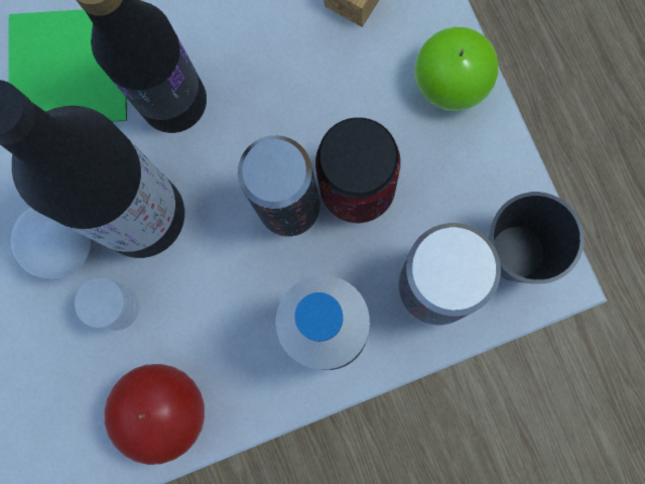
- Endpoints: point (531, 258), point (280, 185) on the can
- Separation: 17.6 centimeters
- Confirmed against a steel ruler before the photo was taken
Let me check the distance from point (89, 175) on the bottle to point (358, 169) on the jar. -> 14.4 centimeters.
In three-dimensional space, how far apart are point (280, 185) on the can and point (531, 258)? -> 17.6 centimeters.
